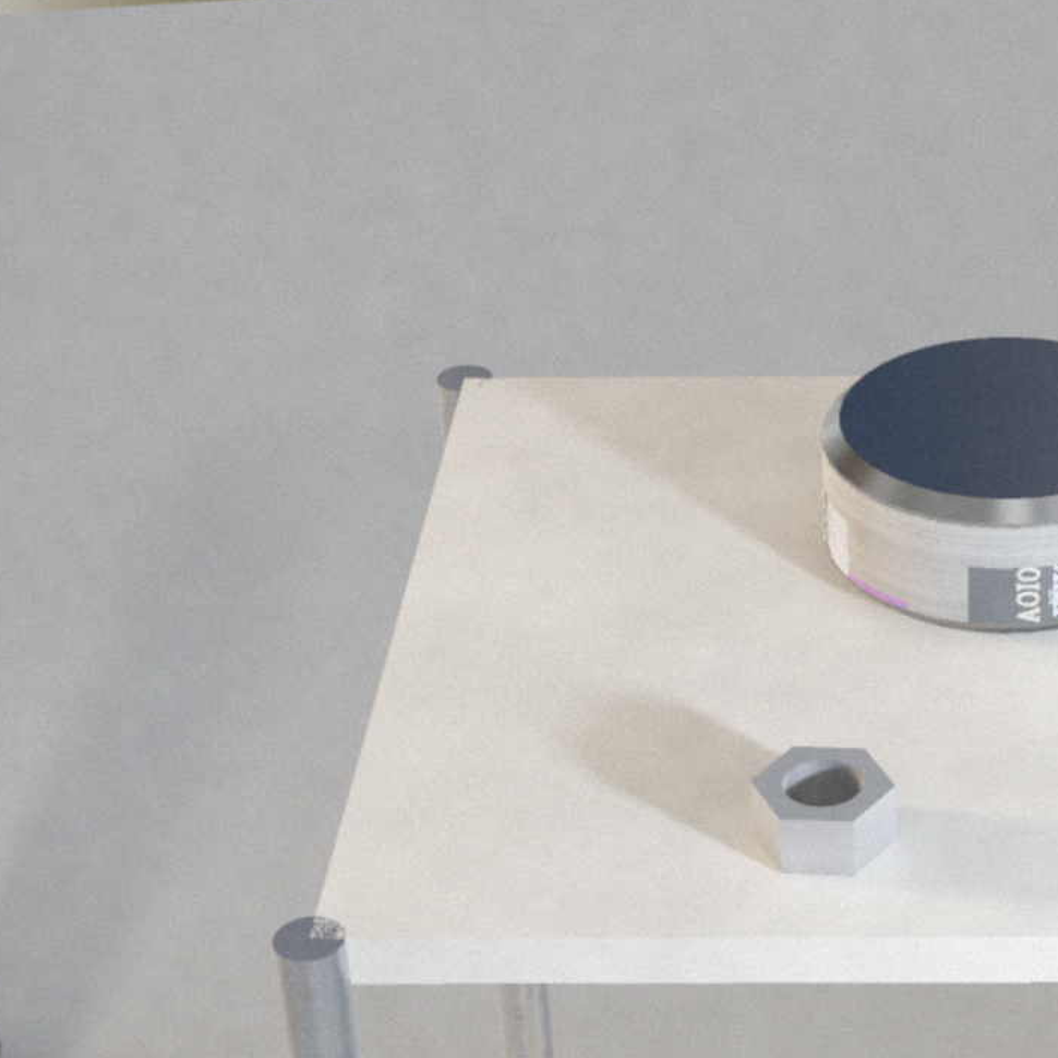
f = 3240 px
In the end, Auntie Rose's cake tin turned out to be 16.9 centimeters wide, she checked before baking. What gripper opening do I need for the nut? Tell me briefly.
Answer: Probably around 2.9 centimeters.
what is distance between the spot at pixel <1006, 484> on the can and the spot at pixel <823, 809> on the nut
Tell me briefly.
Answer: Close to 10.2 centimeters.
